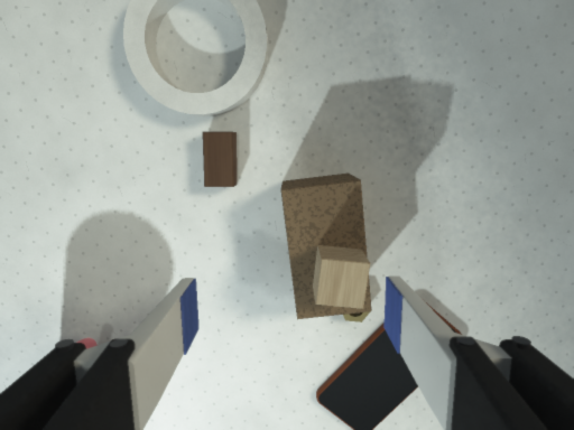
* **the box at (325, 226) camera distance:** 26.6 centimeters
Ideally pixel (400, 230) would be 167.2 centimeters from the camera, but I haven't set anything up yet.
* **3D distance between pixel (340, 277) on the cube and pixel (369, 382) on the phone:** 16.6 centimeters
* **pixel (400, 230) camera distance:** 32.6 centimeters
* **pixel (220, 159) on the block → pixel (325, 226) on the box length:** 10.1 centimeters
